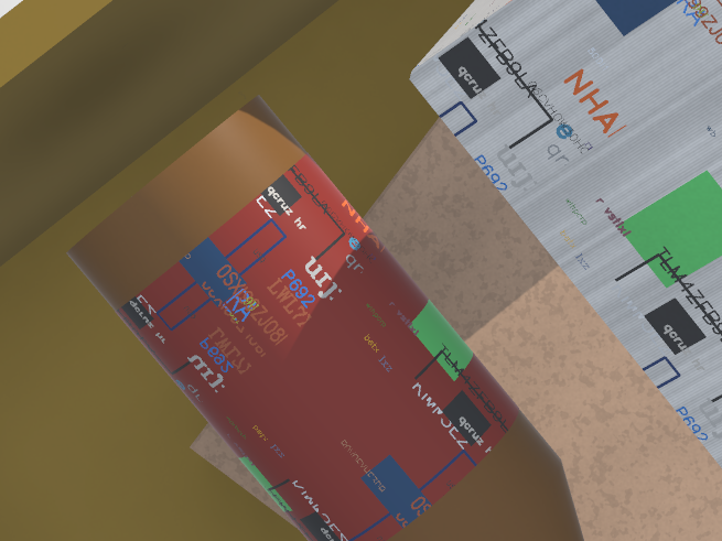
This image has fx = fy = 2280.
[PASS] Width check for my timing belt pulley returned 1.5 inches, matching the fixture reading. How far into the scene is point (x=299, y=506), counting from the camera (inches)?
Depth: 18 inches.
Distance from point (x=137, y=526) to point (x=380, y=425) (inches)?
Roughly 4 inches.
